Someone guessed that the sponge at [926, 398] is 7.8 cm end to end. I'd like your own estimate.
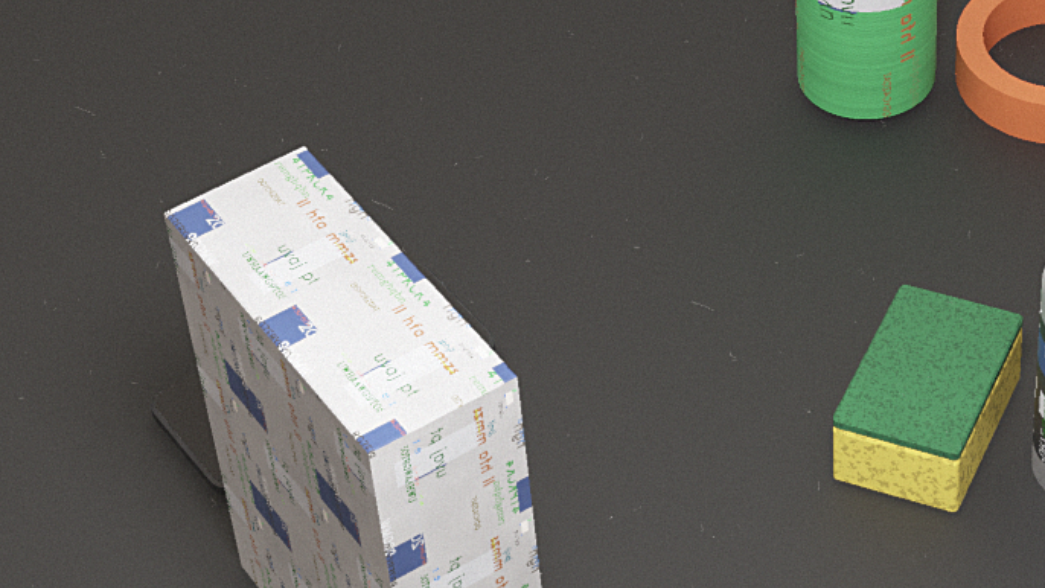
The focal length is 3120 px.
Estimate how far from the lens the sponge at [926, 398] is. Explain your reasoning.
Real size ≈ 9.2 cm
Edges: (882, 491), (970, 302)
Size in the image = √((970 - 882)² + (491 - 302)²) = 208 px
Distance from the camera = focal length · real size / size in the image = 3120 · 9.2 / 208 = 138.0 cm
